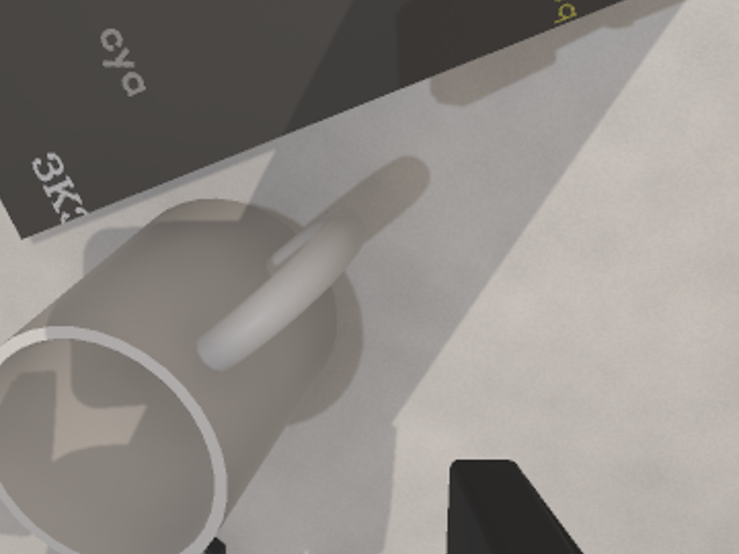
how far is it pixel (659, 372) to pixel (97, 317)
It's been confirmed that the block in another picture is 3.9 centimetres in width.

As the crow flies, pixel (659, 372) to pixel (97, 317) is 14.2 centimetres.

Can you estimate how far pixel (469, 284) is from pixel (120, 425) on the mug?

A straight line from pixel (120, 425) on the mug to pixel (469, 284) would be 10.2 centimetres long.

